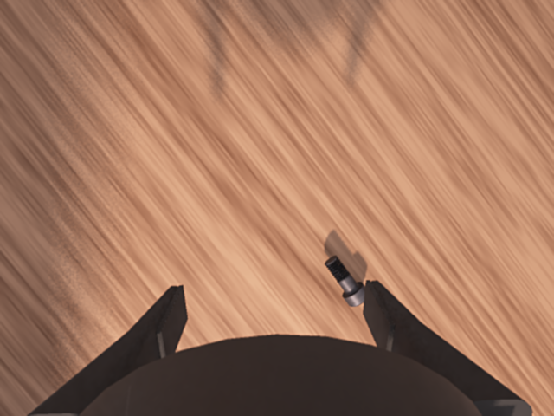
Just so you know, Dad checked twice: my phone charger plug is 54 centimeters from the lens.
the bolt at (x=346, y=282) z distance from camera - 18 centimeters
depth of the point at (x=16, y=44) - 18 centimeters
